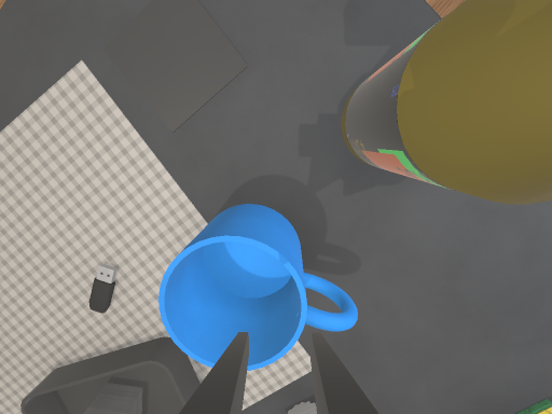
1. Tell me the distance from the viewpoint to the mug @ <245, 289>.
approximately 23.5 centimetres
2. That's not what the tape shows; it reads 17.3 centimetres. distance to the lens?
17.3 centimetres
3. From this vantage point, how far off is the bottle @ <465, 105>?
approximately 5.4 centimetres
